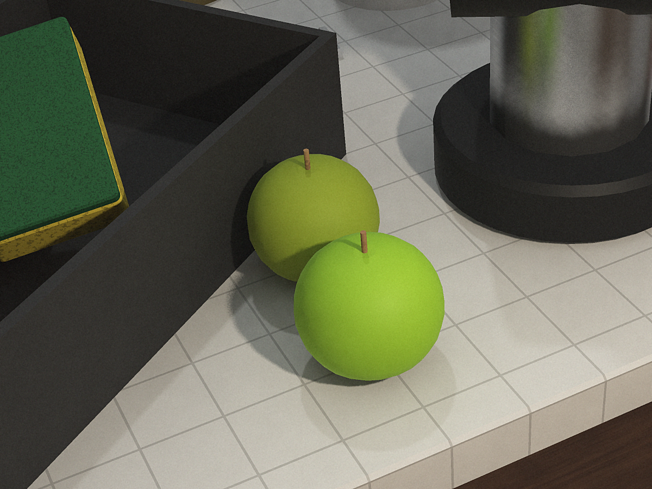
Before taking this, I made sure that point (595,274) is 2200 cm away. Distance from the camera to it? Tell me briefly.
Roughly 58.8 cm. The 2200 cm figure must have the wrong number or unit.
